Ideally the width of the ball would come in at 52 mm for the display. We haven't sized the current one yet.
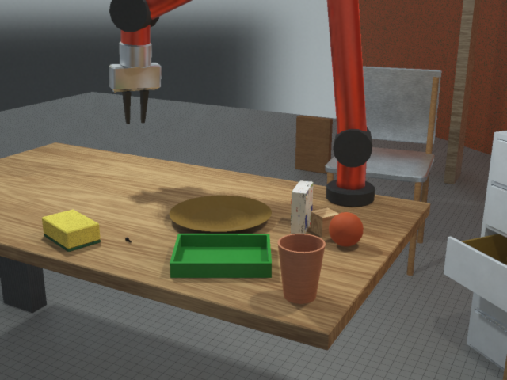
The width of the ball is 64 mm.
